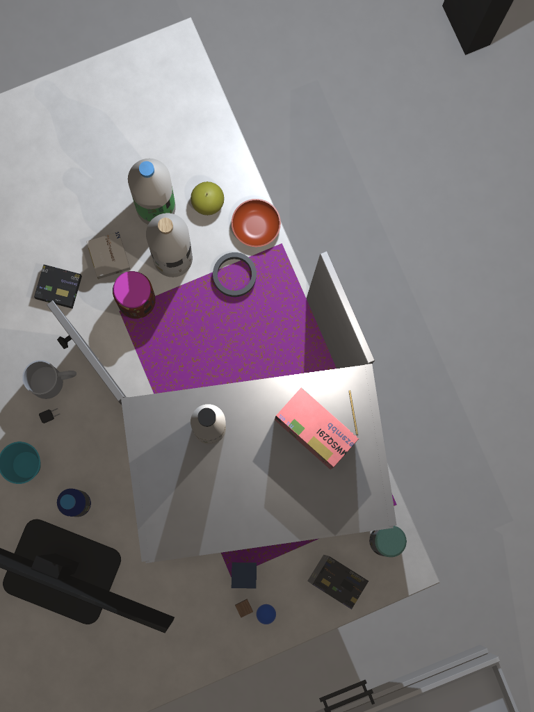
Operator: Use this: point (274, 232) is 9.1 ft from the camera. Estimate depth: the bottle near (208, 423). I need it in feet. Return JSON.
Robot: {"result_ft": 6.7}
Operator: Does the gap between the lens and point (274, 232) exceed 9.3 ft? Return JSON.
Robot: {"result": false}
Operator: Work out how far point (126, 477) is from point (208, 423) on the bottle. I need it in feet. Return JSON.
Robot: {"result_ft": 2.3}
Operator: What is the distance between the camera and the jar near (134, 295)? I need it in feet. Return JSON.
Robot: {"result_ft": 8.6}
